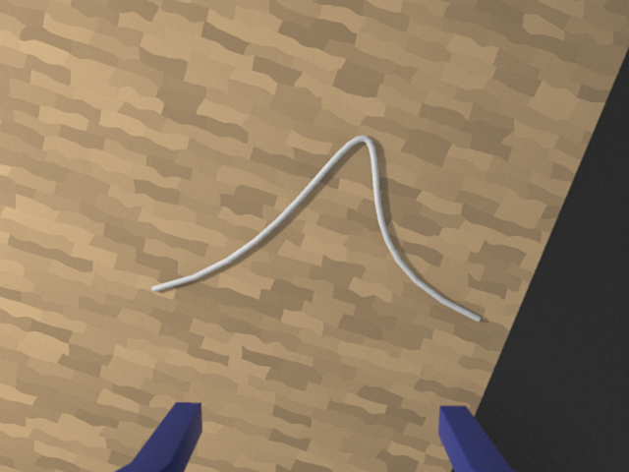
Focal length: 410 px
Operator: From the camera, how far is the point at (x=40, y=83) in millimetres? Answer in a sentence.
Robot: The point at (x=40, y=83) is at a depth of 330mm.
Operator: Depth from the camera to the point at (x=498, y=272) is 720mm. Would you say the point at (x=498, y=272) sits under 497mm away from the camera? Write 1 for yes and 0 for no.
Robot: 0
